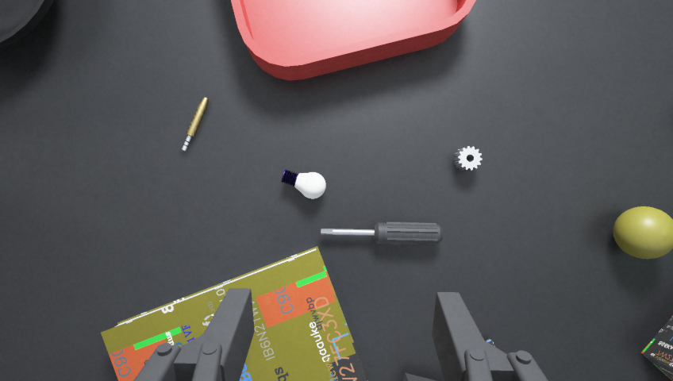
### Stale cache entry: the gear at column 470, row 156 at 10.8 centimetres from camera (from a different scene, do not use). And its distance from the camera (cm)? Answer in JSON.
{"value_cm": 35.2}

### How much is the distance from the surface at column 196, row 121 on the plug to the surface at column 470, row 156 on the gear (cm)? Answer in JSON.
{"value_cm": 23.3}

